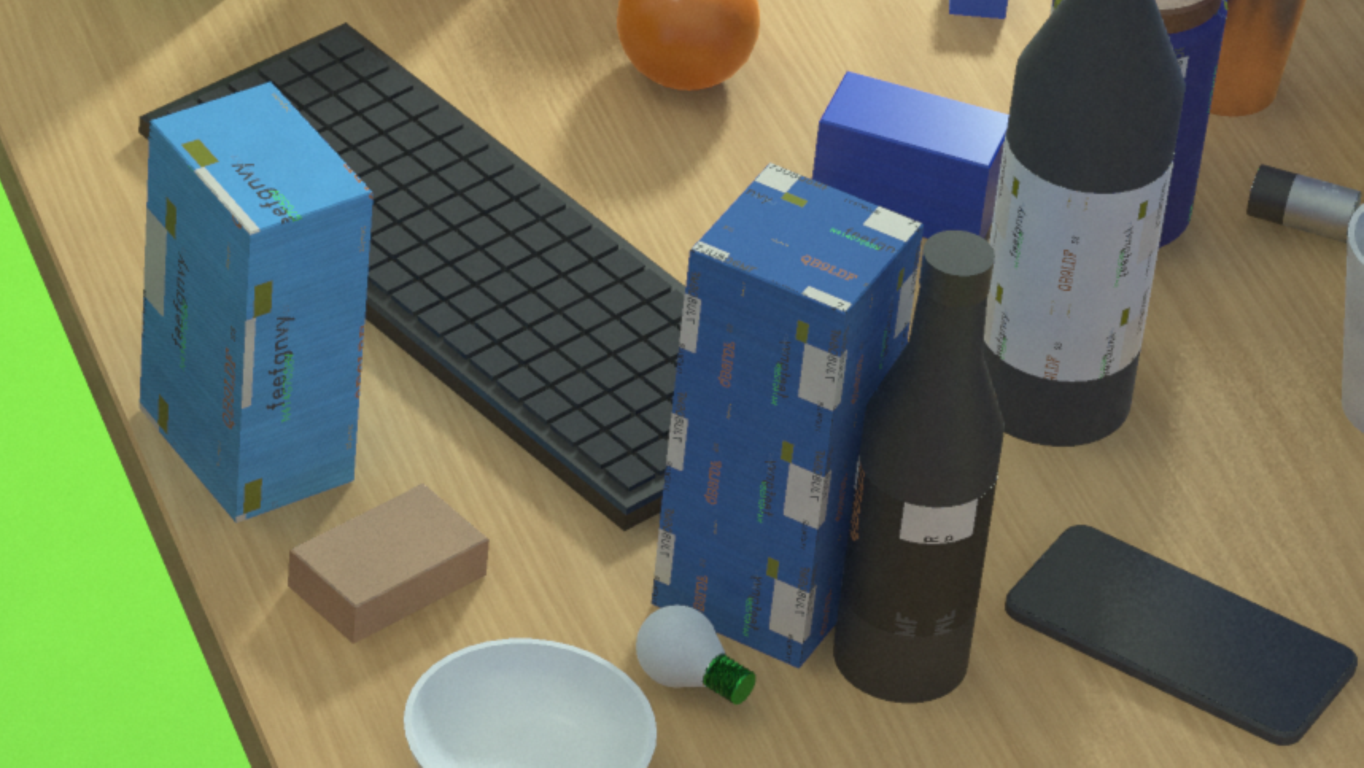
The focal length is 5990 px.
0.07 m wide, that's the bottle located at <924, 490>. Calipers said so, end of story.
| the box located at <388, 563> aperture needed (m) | 0.06 |
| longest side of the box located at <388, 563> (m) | 0.1 |
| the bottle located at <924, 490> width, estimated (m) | 0.07 |
